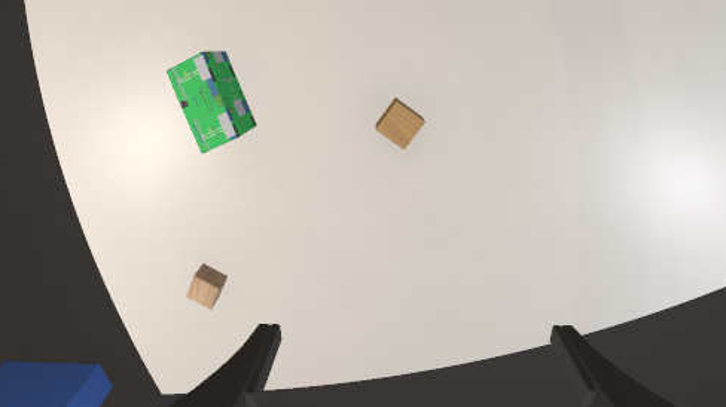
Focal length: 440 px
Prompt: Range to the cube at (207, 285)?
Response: around 41.8 cm

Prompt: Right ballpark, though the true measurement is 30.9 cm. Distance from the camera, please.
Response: 30.9 cm

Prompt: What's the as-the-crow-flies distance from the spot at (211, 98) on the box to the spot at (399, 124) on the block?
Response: around 11.3 cm

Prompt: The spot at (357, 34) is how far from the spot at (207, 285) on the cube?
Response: around 20.6 cm

